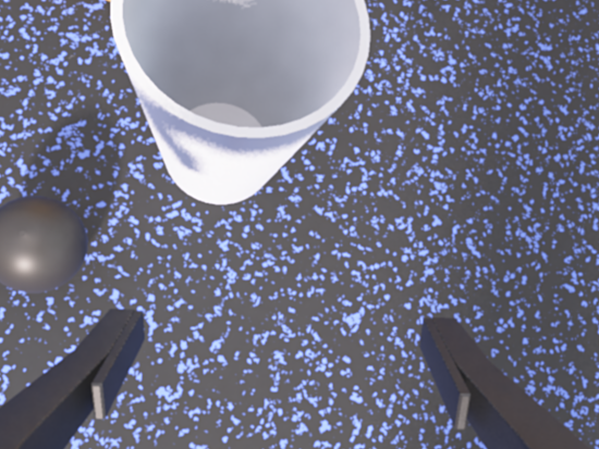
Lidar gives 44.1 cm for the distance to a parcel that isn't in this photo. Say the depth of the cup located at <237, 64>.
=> 23.5 cm
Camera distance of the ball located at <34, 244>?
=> 19.7 cm
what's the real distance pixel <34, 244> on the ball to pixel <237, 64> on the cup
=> 11.4 cm
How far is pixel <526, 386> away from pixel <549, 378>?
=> 1.4 cm
